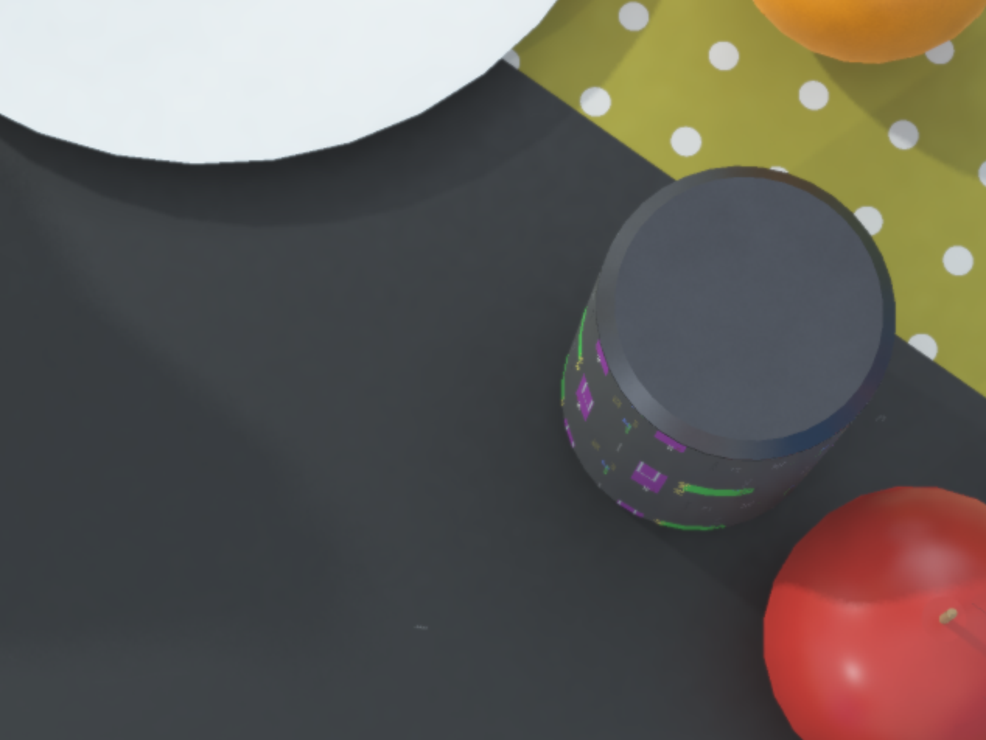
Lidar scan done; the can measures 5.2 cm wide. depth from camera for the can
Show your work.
Actual size: about 5.2 cm (from the question)
Endpoints: (591, 296), (864, 405)
Apparent size = sqrt((864 - 591)^2 + (405 - 296)^2) = 294 px
Focal length: about 3180 px
Distance = focal length * actual size / apparent size = 3180 * 5.2 / 294 = 56.2 cm
